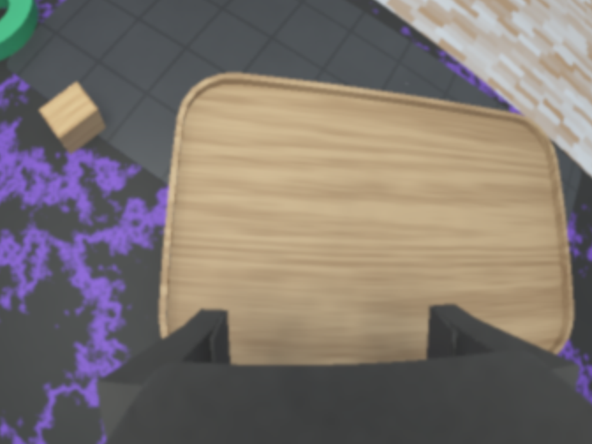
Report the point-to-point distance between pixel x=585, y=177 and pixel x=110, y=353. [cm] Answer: roughly 39.4 cm
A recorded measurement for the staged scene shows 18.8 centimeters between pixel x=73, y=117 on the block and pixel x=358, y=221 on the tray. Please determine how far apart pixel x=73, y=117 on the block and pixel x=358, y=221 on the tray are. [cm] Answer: 18.8 cm
